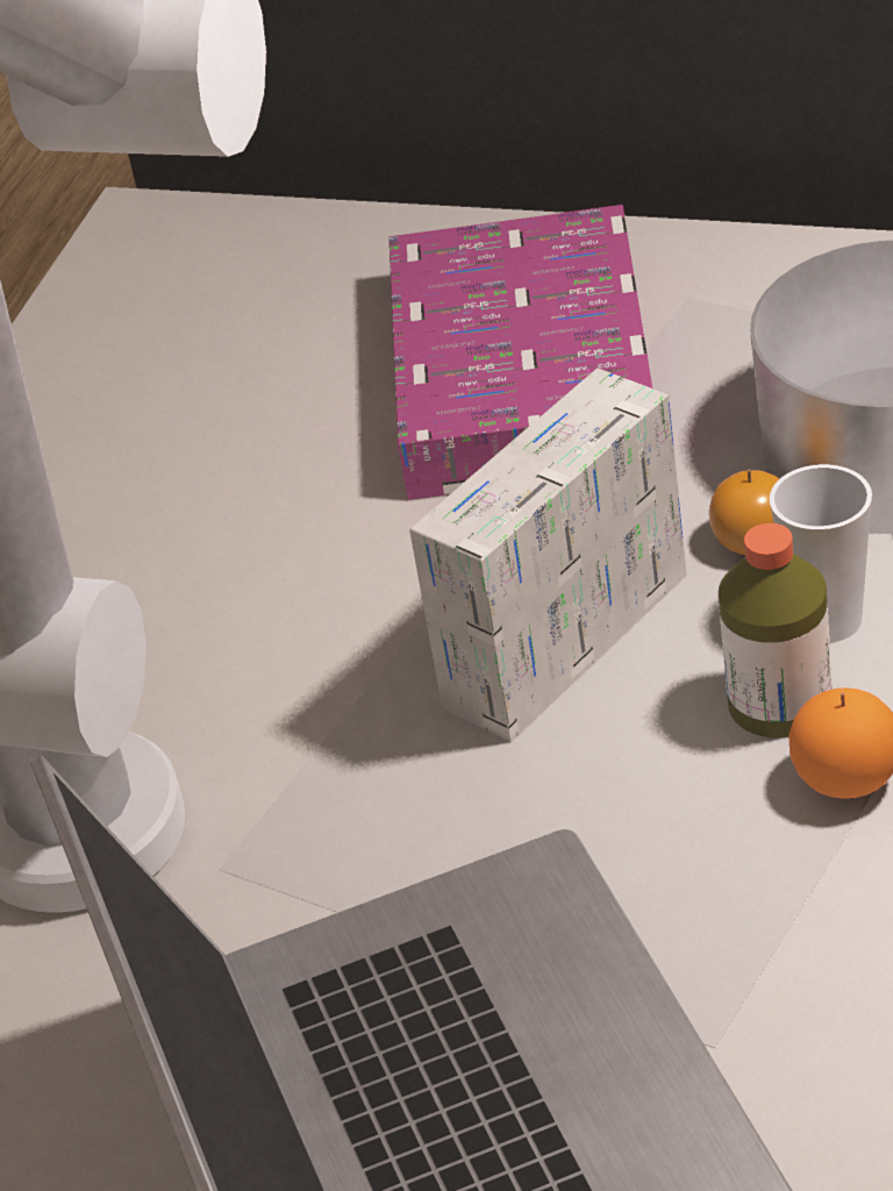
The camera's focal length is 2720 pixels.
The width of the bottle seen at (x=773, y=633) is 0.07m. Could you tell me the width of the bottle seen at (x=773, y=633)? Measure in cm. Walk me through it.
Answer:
Real size = 7.0 cm (from the question)
Answer: 7.0 cm
